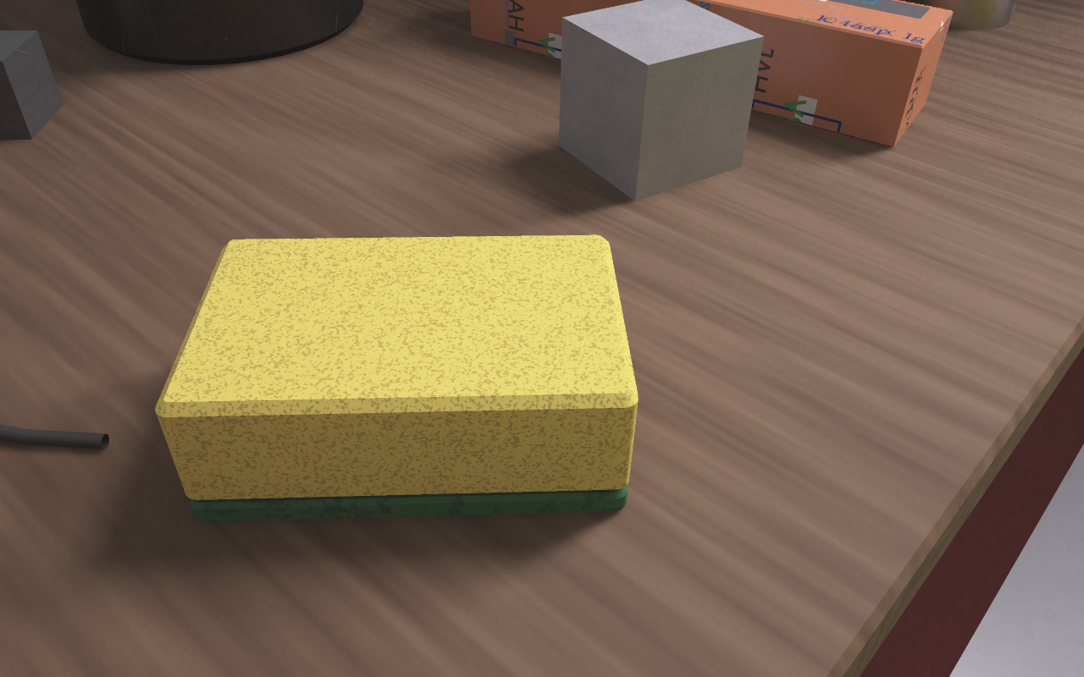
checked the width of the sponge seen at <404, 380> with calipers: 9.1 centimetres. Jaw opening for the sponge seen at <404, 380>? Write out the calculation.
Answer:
Real size = 9.1 cm (your figure)
There's nothing to calculate: the width is 9.1 cm.
